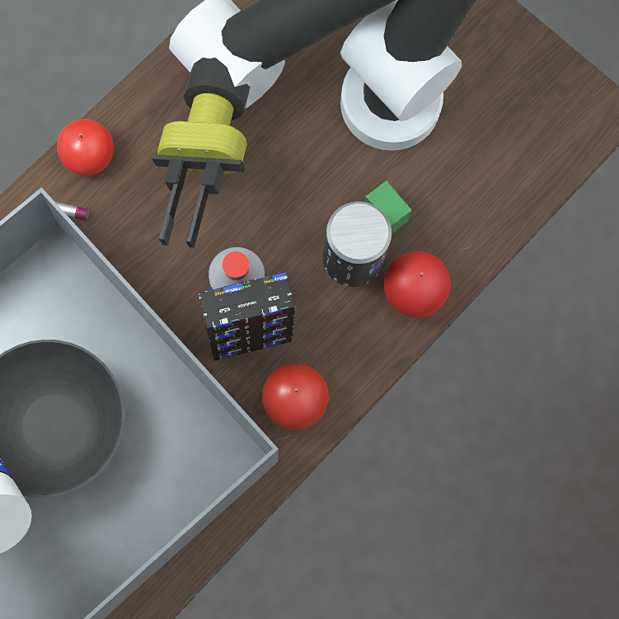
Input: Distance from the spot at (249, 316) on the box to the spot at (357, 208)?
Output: 0.2 meters
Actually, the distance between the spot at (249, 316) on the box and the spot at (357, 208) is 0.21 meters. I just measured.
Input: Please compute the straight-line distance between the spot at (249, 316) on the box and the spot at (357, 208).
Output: 0.21 meters
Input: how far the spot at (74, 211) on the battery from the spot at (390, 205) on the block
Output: 0.41 meters
